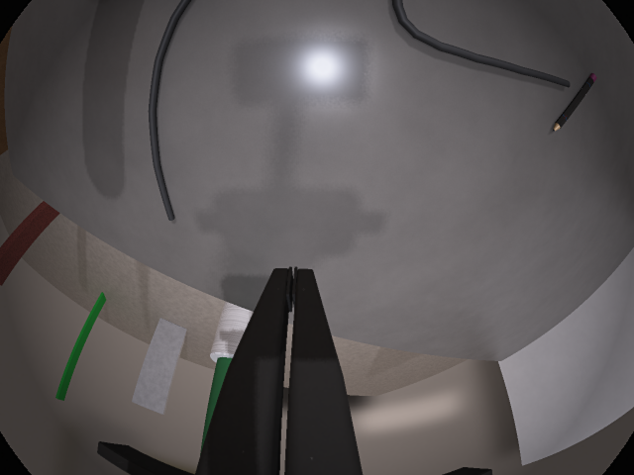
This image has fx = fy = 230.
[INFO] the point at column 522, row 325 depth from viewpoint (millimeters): 349
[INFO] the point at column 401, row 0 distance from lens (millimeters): 71
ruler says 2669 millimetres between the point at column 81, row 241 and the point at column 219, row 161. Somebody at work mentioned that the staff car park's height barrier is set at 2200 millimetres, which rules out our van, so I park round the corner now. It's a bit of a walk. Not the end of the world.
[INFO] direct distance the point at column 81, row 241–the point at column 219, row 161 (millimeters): 2669
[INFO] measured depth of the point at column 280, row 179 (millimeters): 156
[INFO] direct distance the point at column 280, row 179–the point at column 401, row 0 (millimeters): 142
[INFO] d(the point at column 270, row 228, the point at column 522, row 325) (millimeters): 576
